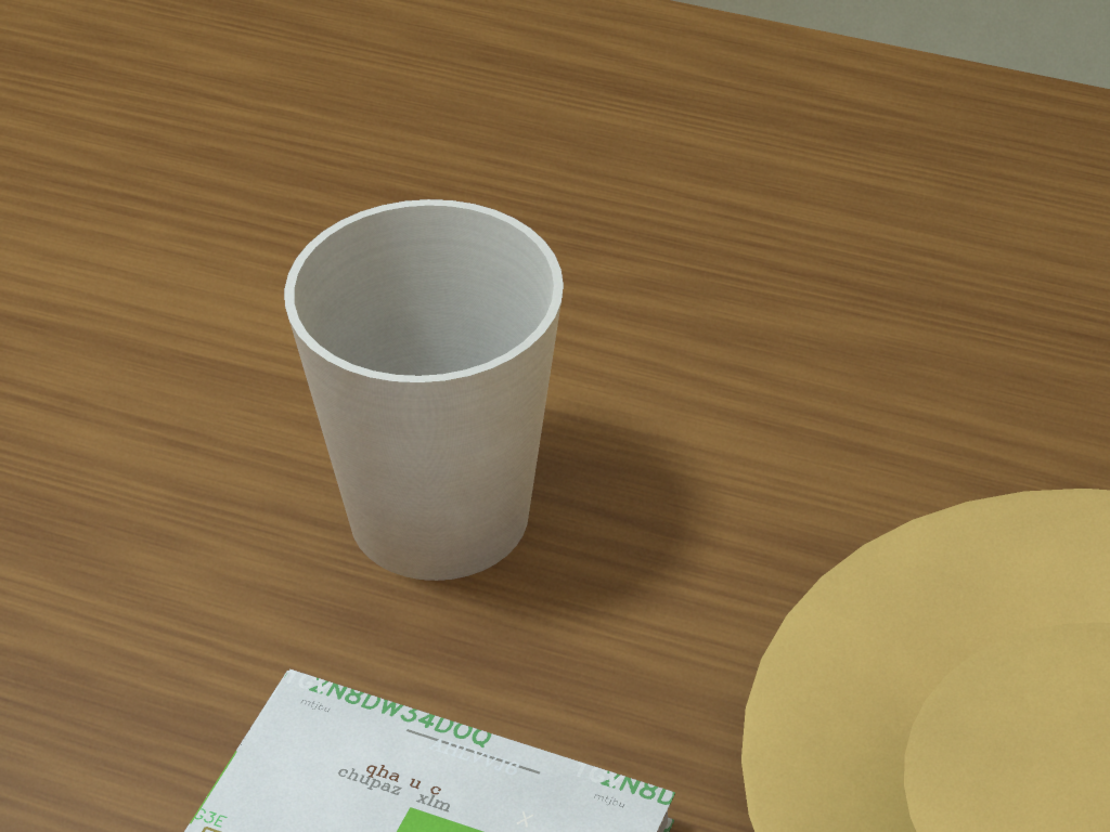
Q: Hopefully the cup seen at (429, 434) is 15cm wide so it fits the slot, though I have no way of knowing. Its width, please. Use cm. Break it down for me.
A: Depth ≈ 78.3 cm
Edge pixels: (320, 421), (553, 352)
Size in pixels = √((553 - 320)² + (421 - 352)²) = 243 px
Focal length ≈ 2470 px
Physical size = depth × size in pixels / focal length = 78.3 × 243 / 2470 = 7.7 cm
